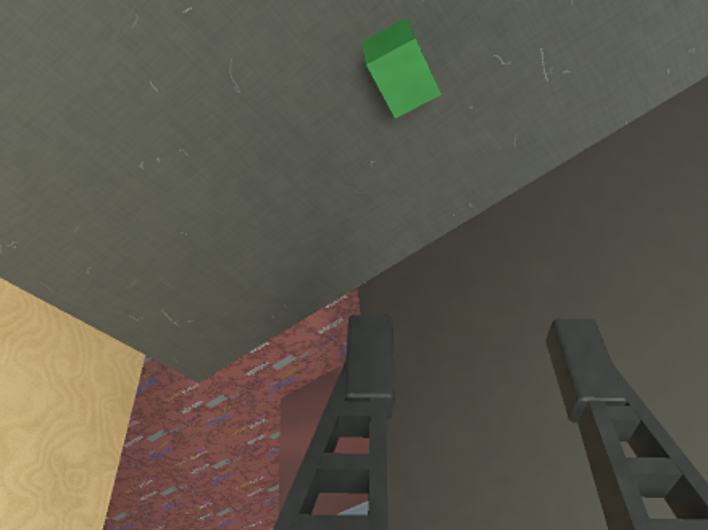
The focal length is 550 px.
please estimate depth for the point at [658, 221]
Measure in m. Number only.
0.76
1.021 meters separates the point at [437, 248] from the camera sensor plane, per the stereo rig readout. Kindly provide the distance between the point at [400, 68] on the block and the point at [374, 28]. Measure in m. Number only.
0.04
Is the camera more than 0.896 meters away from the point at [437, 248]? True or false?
True
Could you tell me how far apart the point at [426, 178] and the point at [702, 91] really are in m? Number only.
0.655
